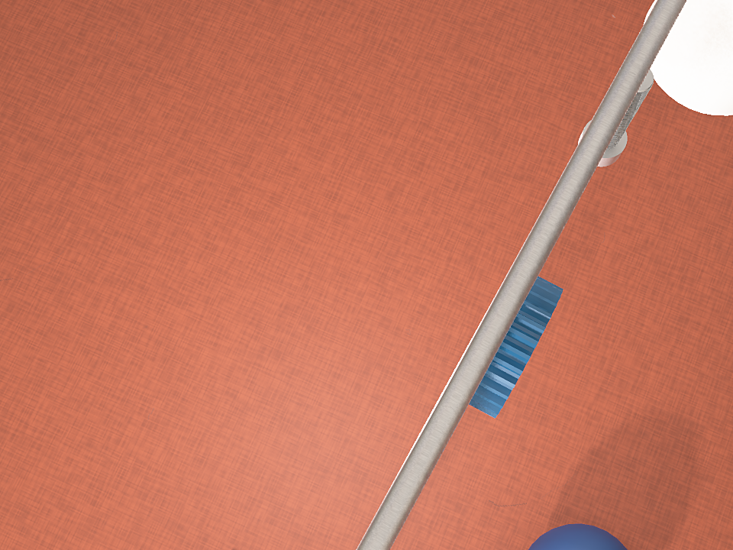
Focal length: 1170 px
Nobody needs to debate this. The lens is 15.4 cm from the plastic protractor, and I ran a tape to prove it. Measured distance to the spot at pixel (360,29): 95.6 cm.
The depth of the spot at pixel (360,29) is 95.6 cm.
